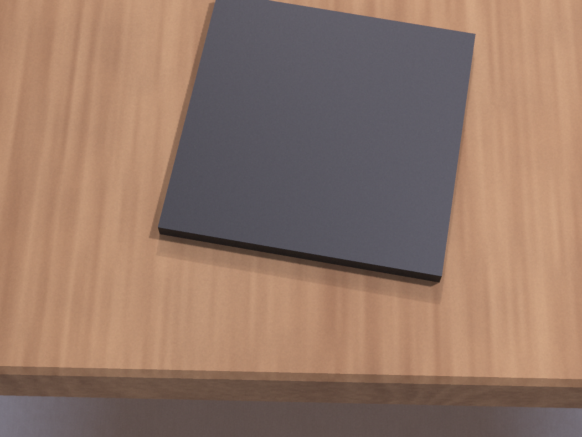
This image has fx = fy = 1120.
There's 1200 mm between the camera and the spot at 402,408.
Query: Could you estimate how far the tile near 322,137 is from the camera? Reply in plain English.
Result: It's 356 mm away.
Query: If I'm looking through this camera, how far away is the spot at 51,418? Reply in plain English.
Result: It's 1195 mm away.
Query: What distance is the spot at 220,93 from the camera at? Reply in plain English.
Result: Depth: 363 mm.
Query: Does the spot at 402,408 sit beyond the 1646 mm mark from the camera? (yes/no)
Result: no
